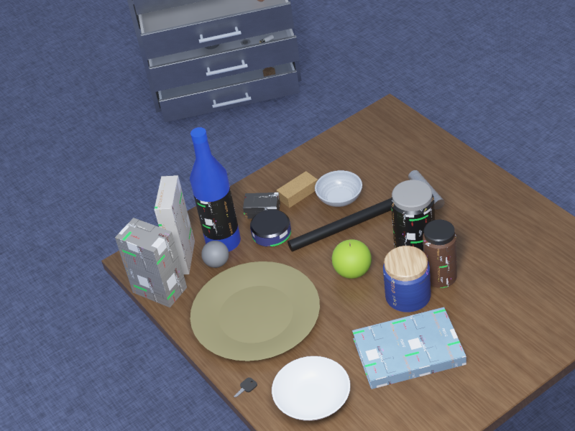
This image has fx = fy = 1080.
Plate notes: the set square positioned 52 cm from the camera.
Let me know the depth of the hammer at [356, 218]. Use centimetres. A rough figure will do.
I'd estimate 229 cm.
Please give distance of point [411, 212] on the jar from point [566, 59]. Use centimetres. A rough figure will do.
About 187 cm, straight-line.
